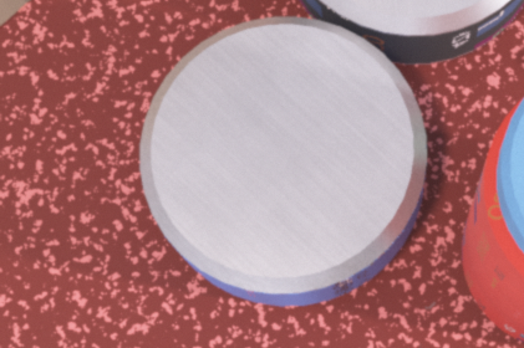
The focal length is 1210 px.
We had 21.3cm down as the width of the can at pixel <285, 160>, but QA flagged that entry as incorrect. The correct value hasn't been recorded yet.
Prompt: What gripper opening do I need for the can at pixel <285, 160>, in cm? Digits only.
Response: 8.4

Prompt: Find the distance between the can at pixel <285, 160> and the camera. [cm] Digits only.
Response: 35.2

